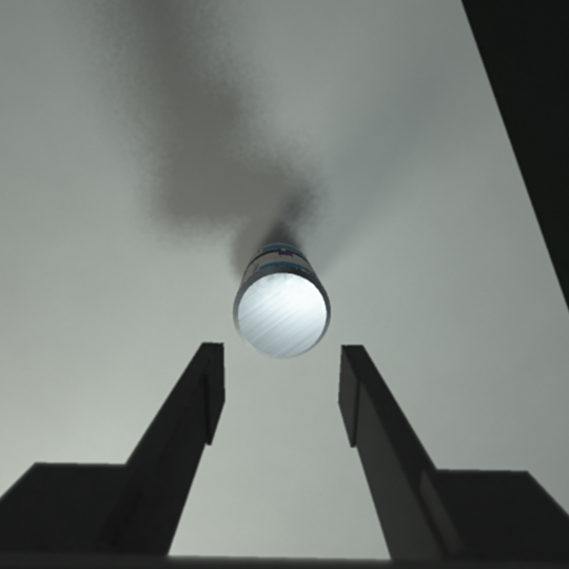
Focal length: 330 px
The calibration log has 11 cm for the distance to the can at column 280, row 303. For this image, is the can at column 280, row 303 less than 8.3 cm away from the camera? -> No.
